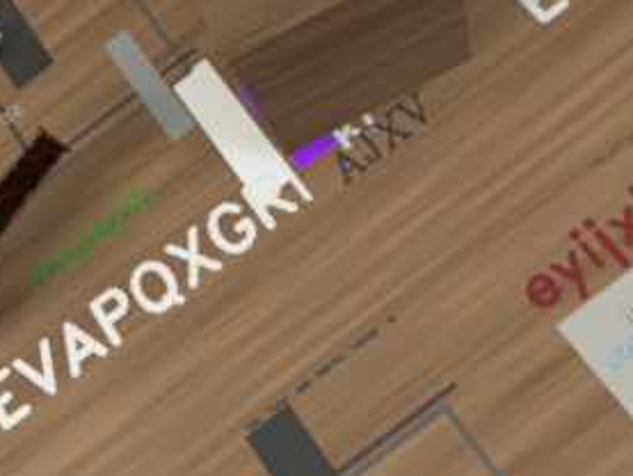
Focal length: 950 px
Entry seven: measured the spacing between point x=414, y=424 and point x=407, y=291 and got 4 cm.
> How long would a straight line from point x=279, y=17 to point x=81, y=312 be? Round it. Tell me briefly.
12 cm
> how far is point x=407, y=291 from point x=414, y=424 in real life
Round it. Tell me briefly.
4 cm
